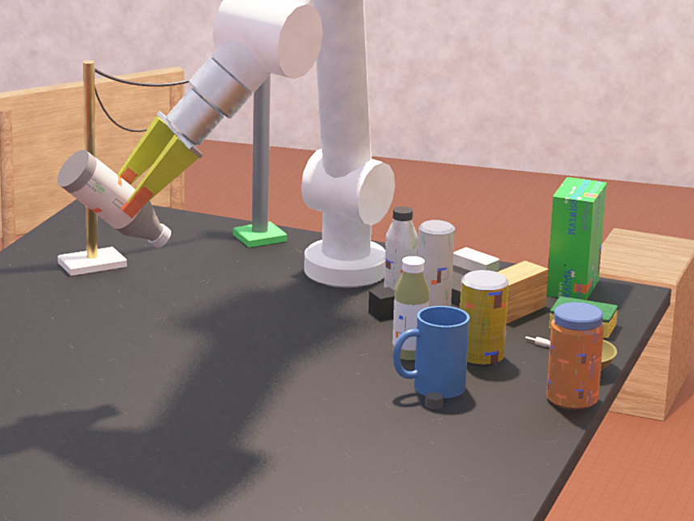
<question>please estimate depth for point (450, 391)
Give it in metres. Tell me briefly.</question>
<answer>2.8 m from the camera.</answer>
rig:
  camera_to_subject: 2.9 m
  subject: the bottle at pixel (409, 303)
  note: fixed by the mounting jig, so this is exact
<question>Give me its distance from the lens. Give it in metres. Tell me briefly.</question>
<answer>The camera is 2.9 m from the bottle at pixel (409, 303).</answer>
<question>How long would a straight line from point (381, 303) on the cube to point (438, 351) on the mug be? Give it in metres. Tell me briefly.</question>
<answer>I get 0.3 m.</answer>
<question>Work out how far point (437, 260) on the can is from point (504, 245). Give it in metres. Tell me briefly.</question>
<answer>I get 2.7 m.</answer>
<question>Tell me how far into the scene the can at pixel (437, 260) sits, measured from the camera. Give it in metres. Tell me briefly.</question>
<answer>The depth is 3 m.</answer>
